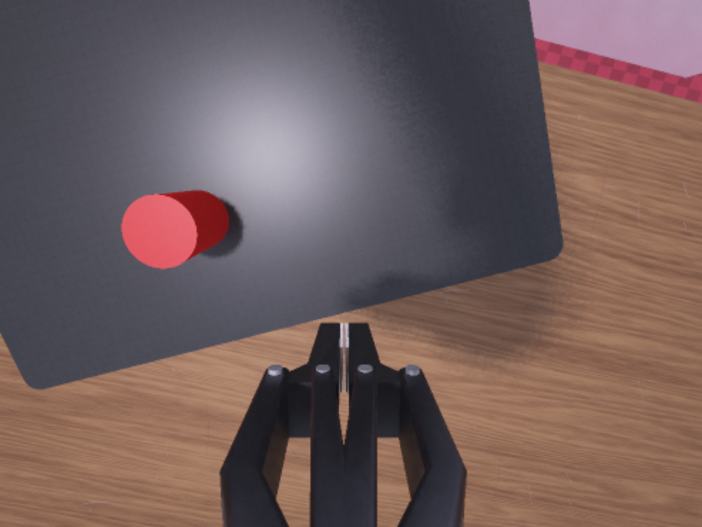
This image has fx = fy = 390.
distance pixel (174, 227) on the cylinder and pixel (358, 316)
17.4 cm
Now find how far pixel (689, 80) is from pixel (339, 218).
123.9 cm
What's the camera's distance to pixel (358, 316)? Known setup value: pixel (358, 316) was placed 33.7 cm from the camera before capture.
33.7 cm
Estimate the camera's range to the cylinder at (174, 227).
24.5 cm
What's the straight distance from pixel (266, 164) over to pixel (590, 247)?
27.5 cm
